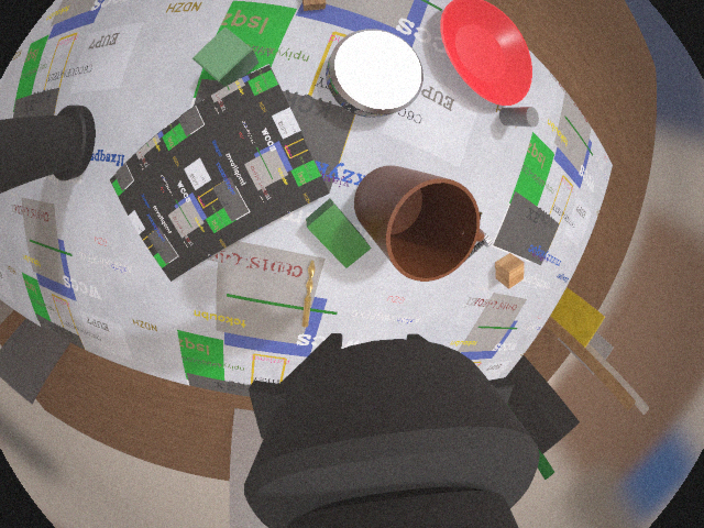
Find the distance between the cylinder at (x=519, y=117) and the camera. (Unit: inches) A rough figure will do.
The cylinder at (x=519, y=117) sits about 8 inches away.
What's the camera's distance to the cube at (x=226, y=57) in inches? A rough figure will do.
5 inches.
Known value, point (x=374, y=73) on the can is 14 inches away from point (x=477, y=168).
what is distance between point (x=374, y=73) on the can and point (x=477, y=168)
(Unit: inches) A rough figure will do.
14 inches, going by the figure you gave.
